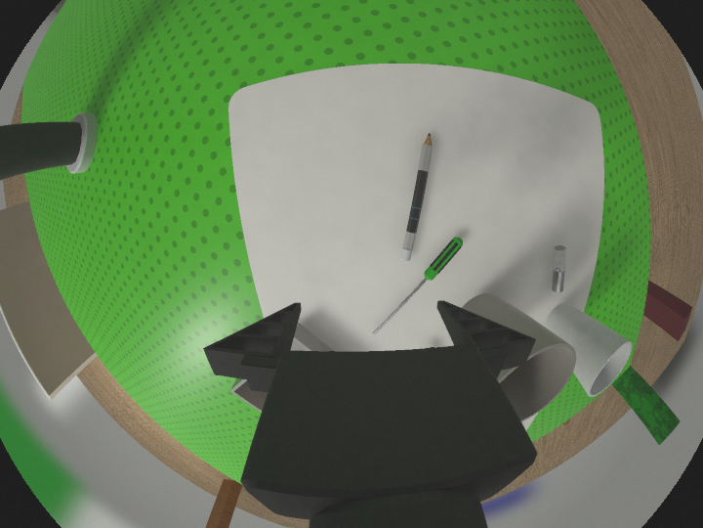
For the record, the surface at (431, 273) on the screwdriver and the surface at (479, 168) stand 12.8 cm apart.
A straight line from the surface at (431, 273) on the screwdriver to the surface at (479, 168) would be 12.8 cm long.
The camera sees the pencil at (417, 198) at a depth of 23.1 cm.
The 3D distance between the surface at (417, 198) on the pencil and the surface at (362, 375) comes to 19.3 cm.
